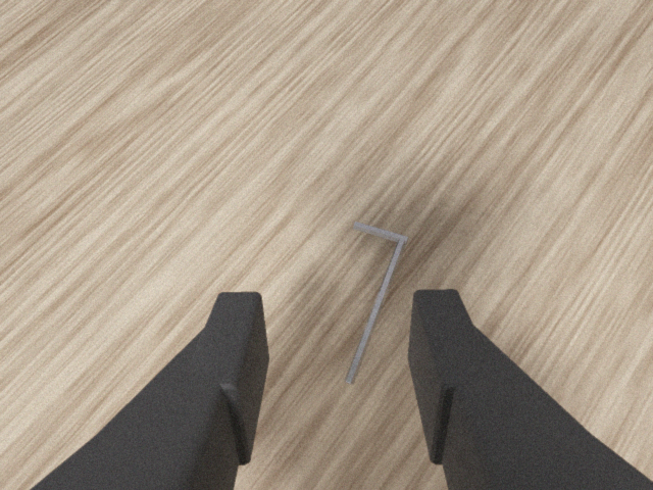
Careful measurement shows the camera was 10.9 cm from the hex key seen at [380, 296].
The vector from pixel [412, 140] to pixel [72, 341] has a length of 12 cm.
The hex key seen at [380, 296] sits 10.9 cm from the camera.
